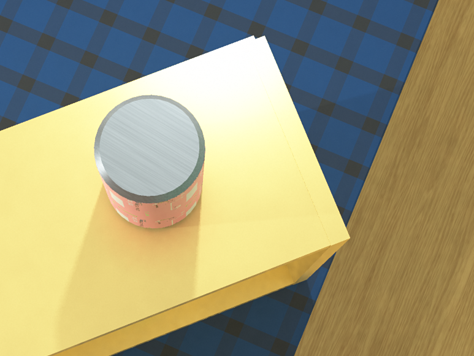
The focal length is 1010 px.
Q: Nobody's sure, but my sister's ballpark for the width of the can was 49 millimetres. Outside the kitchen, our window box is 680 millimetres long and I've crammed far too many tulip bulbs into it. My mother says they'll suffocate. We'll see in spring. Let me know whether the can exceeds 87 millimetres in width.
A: No.
